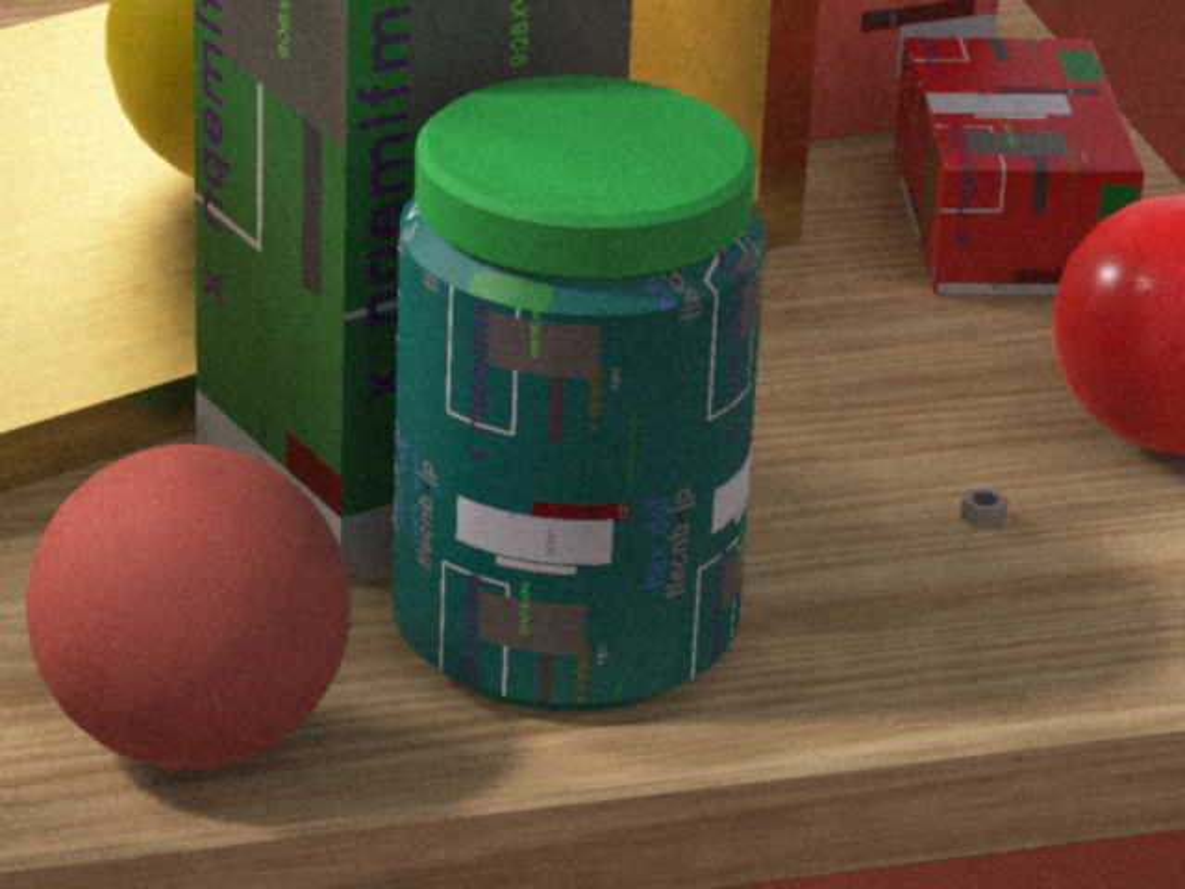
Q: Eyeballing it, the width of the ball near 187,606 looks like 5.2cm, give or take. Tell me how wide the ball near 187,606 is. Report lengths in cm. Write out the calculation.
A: Depth ≈ 85.6 cm
Endpoints: (26, 607), (350, 607)
Size in pixels = 350 - 26 = 324 px
Focal length ≈ 4210 px
Real size = depth * size in pixels / focal length = 85.6 * 324 / 4210 = 6.6 cm
